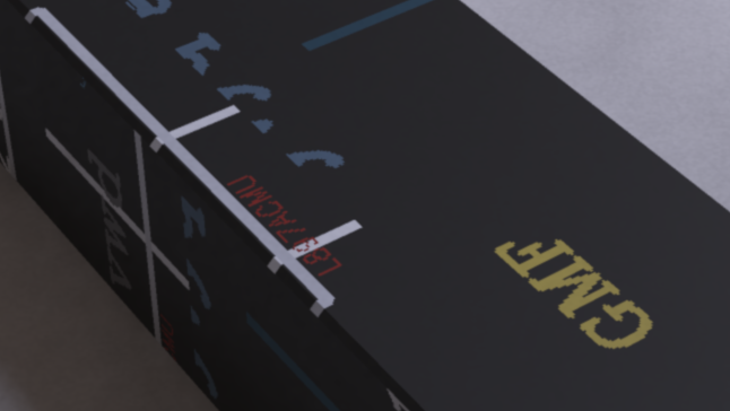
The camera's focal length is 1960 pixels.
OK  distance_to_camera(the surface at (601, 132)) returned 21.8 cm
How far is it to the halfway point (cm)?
It works out to 10.9 cm.
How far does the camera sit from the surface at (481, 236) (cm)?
20.5 cm from the camera.
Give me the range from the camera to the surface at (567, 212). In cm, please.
The depth is 20.8 cm.
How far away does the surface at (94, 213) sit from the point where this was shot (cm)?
24.2 cm.
